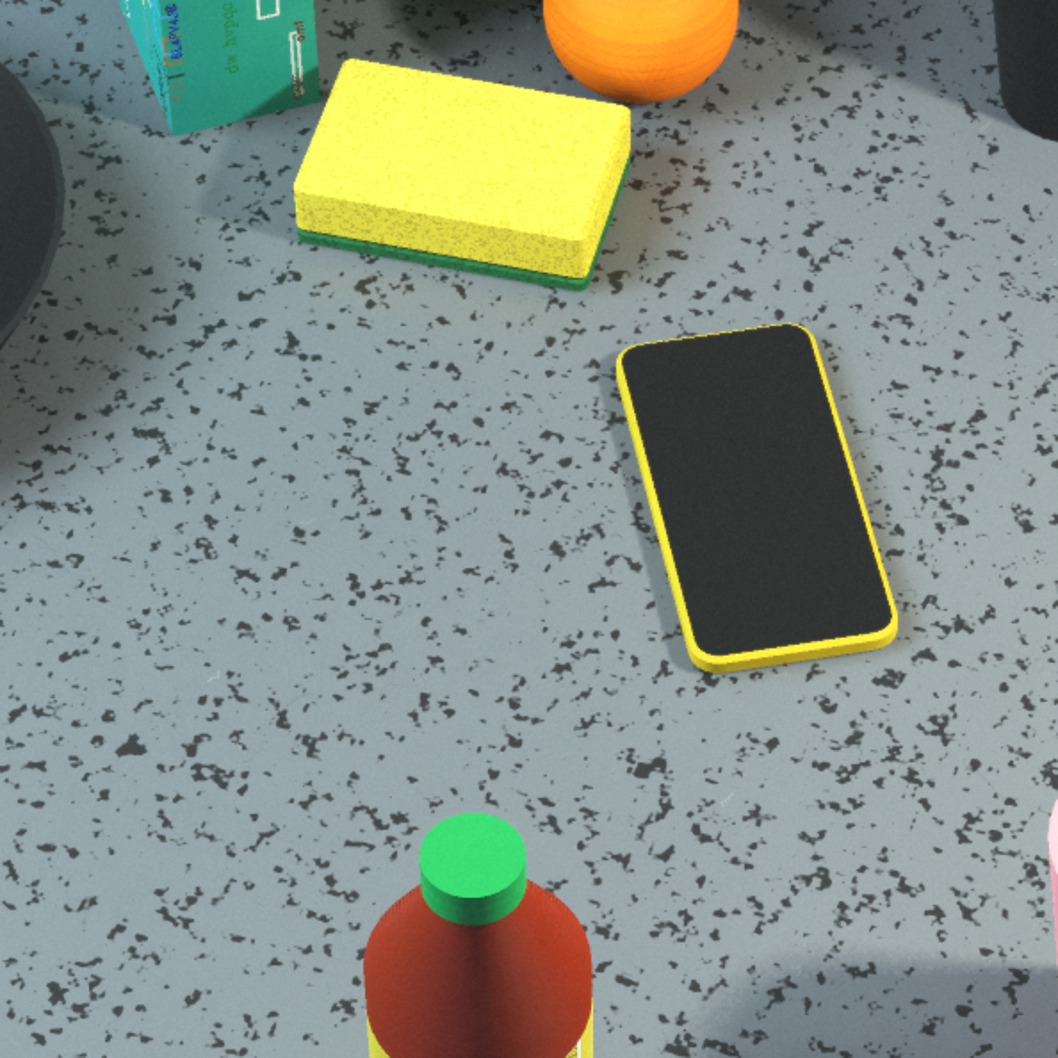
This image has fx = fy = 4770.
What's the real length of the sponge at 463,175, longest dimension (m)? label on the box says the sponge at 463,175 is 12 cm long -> 0.12 meters.
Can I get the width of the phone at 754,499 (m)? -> 0.08 meters.
